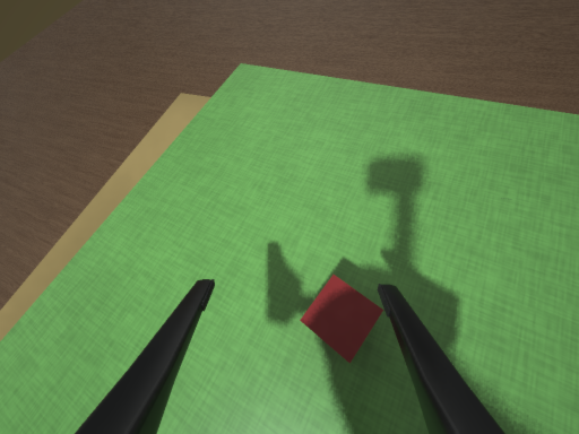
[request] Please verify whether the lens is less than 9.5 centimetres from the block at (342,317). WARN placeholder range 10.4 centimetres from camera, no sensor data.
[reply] no
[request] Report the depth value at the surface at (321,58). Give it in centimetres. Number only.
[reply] 189.3
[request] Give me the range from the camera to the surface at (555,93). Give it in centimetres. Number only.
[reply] 137.6
